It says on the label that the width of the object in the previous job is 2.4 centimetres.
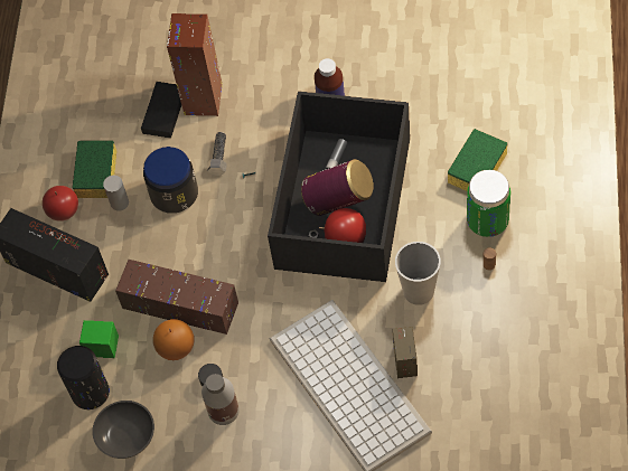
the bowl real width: 10 centimetres
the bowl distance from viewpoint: 272 centimetres
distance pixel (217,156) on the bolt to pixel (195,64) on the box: 18 centimetres
